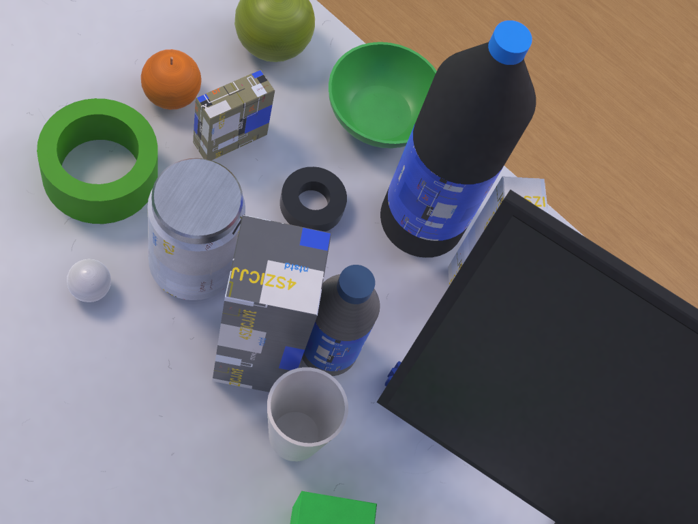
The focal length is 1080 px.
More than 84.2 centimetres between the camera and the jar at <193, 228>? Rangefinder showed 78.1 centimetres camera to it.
no
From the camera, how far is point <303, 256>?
That's 72.1 centimetres.
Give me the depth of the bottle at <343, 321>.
It's 78.1 centimetres away.
